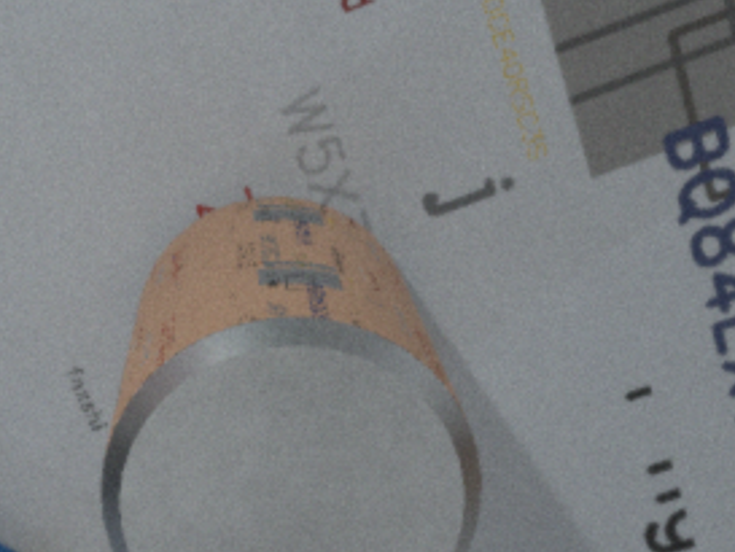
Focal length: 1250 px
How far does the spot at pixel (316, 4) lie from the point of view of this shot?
about 0.32 meters
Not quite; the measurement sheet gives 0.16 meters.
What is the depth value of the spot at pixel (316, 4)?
0.16 meters
